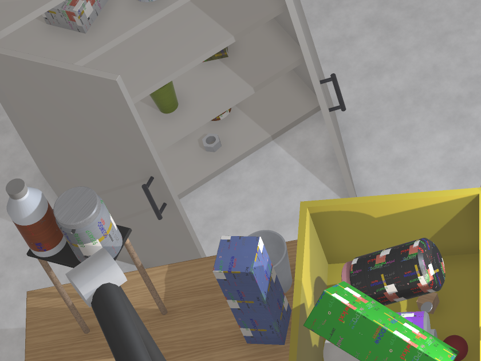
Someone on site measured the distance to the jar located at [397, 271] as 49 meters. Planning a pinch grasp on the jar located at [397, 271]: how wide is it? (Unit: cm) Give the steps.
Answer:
49 meters can't be right, so I'll go by the picture.
Depth ~ 250.8 cm
Endpoints: (386, 249), (401, 301)
Size in pixels = sqrt((401 - 386)**2 + (301 - 249)**2) = 54 px
Focal length ~ 1620 px
True size = depth * size in pixels / focal length = 250.8 * 54 / 1620 = 8.4 cm
